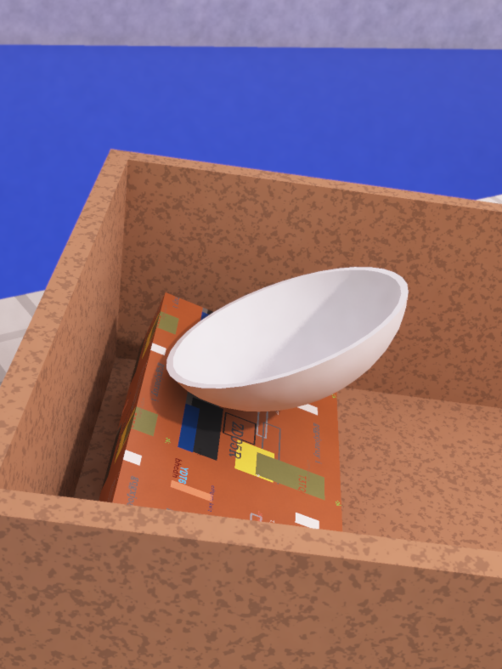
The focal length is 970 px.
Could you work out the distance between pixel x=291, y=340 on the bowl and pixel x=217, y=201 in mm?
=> Approximately 82 mm
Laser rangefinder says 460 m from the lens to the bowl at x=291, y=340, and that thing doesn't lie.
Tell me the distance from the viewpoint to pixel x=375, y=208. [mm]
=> Approximately 479 mm
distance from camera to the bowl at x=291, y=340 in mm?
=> 460 m can't be right. It looks like about 455 mm.
